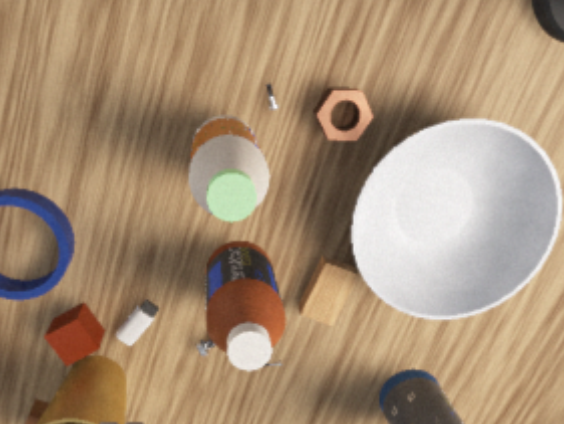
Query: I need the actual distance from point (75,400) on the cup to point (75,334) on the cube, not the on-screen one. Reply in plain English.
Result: The straight-line distance between point (75,400) on the cup and point (75,334) on the cube is 6 cm.
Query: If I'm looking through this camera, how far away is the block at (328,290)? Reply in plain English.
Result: The distance between the lens and the block at (328,290) is 53.1 cm.
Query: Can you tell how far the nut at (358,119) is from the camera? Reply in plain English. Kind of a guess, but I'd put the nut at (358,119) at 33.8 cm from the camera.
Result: The nut at (358,119) has a depth from the camera of 48.9 cm.
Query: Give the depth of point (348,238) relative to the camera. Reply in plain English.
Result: The camera sees point (348,238) at a depth of 53.7 cm.
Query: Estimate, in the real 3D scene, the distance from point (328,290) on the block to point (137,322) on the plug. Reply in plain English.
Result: Between point (328,290) on the block and point (137,322) on the plug, the distance is 17.1 cm.
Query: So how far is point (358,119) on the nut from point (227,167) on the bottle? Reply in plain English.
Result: Going straight from point (358,119) on the nut to point (227,167) on the bottle covers 15.5 cm.
